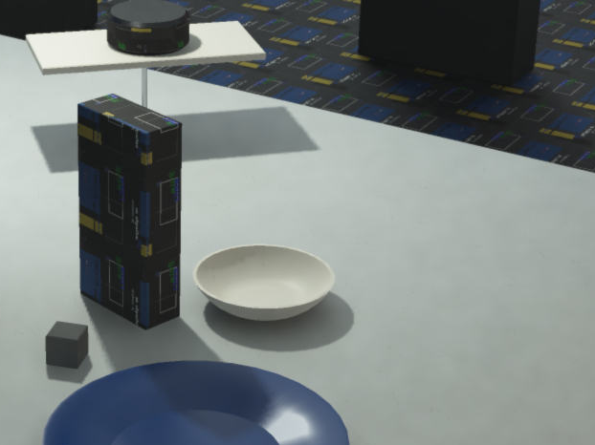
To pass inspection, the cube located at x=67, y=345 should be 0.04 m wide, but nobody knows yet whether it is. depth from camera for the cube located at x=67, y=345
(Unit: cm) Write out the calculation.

True size ~ 3.3 cm
Edge pixels: (46, 342), (87, 347)
Size in pixels = sqrt((87 - 46)**2 + (347 - 342)**2) = 41 px
Focal length ~ 1700 px
Distance = focal length * true size / size in pixels = 1700 * 3.3 / 41 = 136.8 cm
